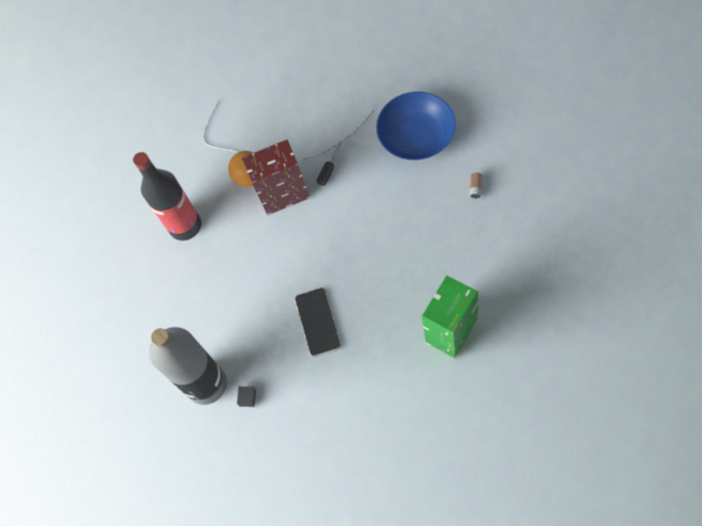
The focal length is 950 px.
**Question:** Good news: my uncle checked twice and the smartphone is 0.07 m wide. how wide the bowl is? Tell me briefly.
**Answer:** The true width of the bowl is 0.17 m.

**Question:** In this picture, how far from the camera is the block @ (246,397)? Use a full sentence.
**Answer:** The camera sees the block @ (246,397) at a depth of 1.9 m.

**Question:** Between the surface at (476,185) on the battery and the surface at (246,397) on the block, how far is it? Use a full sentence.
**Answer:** A straight line from the surface at (246,397) on the block to the surface at (476,185) on the battery would be 0.65 m long.

